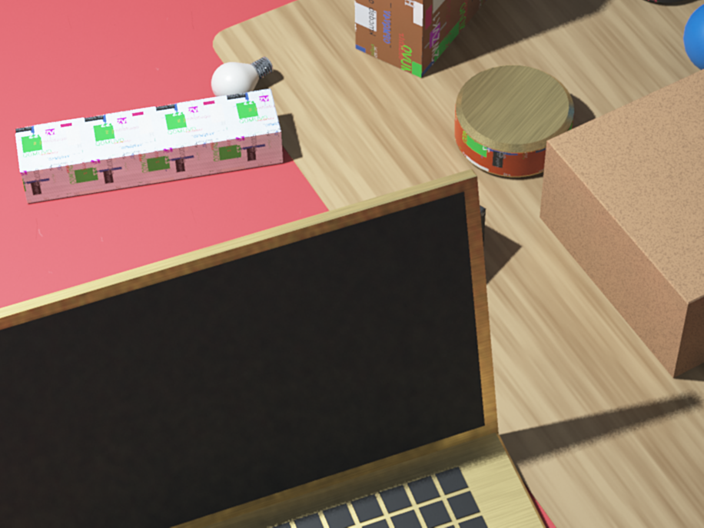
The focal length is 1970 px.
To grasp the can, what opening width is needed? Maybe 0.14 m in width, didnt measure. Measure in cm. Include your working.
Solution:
Depth: about 140.5 cm
Edge pixels: (455, 121), (572, 121)
Apparent span = 572 - 455 = 117 px
Actual span = depth * apparent span / focal length = 140.5 * 117 / 1970 = 8.3 cm
